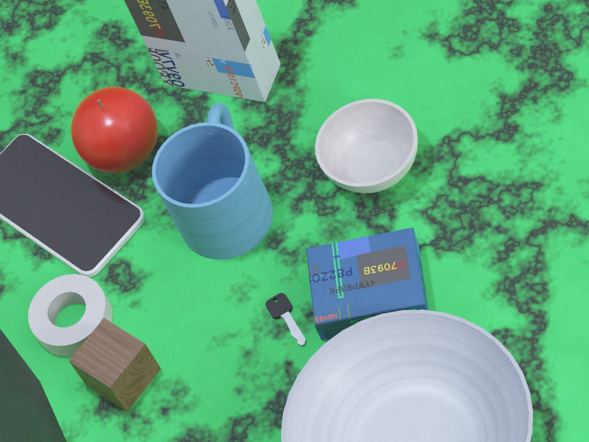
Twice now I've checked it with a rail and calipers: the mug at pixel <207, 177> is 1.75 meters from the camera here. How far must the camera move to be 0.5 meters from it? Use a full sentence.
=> It works out to 1.25 meters.
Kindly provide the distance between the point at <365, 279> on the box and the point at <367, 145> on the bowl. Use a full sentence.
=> Measured point to point, the point at <365, 279> on the box and the point at <367, 145> on the bowl are 0.16 meters apart.
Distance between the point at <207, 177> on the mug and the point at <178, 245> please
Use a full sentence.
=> The segment joining the point at <207, 177> on the mug and the point at <178, 245> has a length of 0.07 meters.
